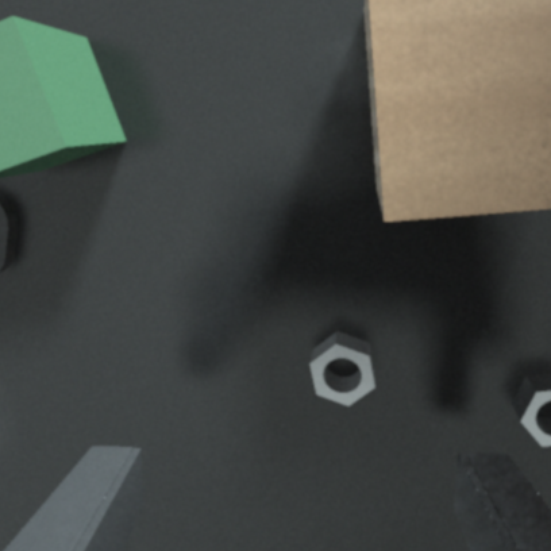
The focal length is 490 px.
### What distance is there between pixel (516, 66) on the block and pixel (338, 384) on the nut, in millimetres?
I'd say 74 mm.

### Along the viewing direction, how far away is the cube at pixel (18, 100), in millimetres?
Somewhere near 83 mm.

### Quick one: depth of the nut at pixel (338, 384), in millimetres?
It's about 110 mm away.

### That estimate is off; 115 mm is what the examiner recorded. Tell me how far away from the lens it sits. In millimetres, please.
From what you told me, 115 mm.

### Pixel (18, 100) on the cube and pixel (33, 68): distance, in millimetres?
I get 7 mm.

